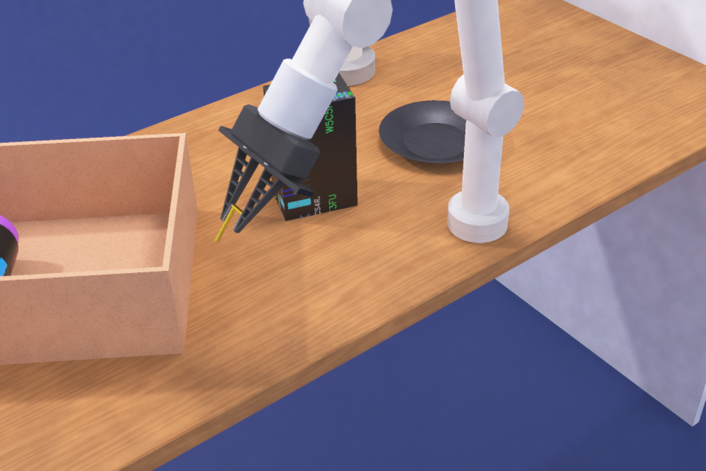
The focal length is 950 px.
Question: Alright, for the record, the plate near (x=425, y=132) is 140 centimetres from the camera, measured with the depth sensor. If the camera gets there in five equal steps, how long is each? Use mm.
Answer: 280 millimeters

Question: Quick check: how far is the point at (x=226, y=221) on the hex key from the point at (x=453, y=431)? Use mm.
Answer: 1090 millimeters

